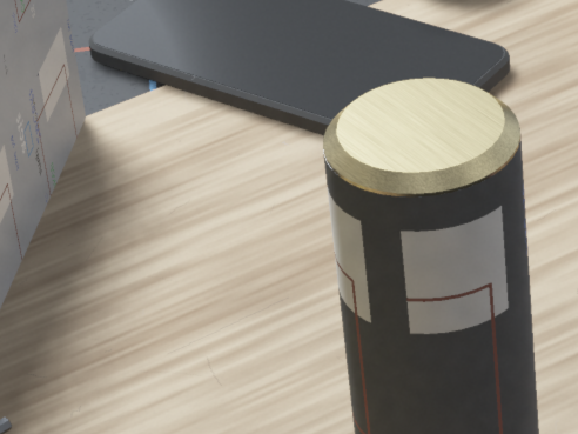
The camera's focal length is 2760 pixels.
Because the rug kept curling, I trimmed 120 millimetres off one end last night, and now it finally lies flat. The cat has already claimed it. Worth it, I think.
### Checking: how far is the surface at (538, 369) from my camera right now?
Approximately 860 millimetres

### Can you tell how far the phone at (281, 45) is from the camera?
Approximately 1015 millimetres

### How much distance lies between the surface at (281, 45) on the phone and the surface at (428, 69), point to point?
Approximately 59 millimetres

